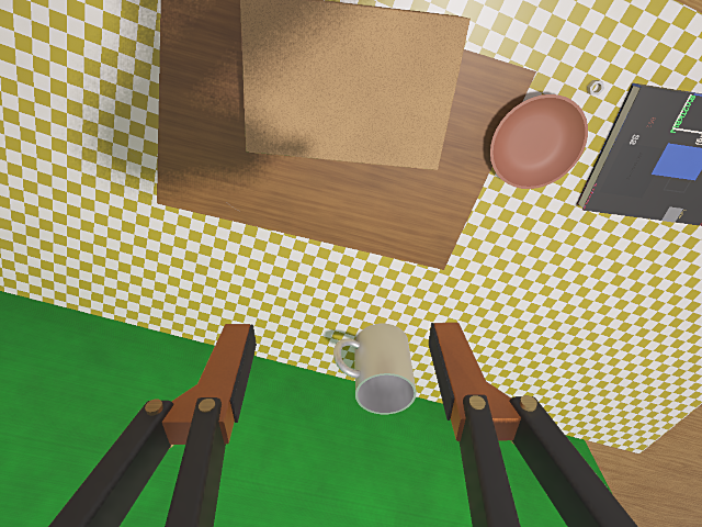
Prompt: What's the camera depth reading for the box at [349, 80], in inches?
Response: 14.9

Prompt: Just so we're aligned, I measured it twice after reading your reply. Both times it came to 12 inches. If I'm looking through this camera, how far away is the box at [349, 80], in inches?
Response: 12

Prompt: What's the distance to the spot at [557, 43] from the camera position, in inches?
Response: 12.8

